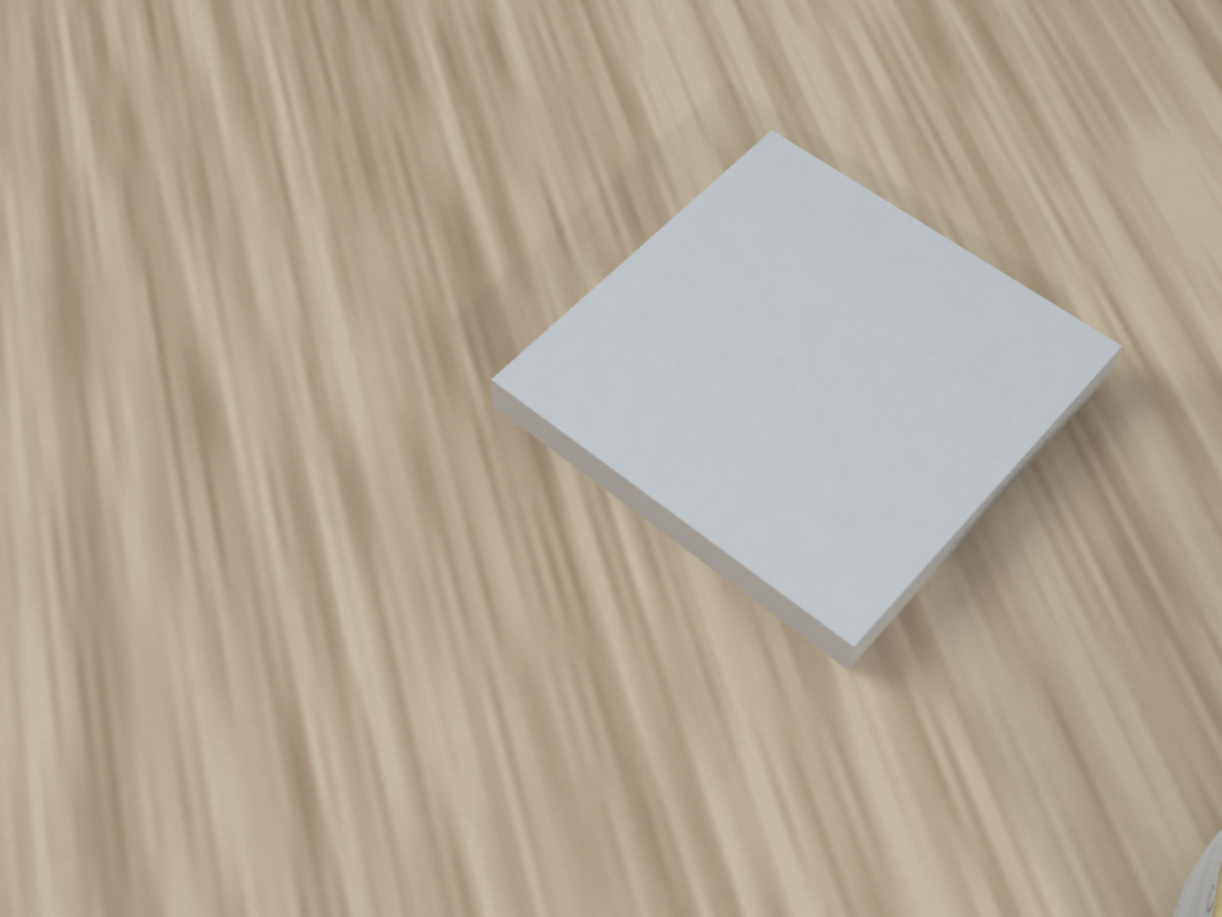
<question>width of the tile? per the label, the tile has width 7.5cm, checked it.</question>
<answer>7.5cm</answer>
